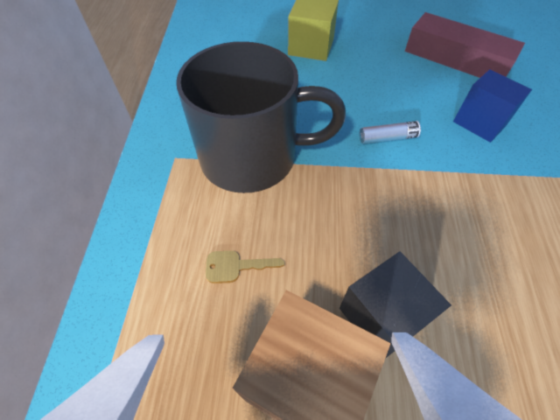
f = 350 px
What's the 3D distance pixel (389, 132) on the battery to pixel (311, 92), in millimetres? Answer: About 92 mm, straight-line.
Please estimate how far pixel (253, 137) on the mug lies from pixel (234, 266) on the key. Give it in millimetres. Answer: 88 mm
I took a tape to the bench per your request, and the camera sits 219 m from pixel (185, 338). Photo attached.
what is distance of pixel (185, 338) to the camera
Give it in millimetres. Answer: I think there's been a mix-up: it looks like 219 mm, not 219 m.
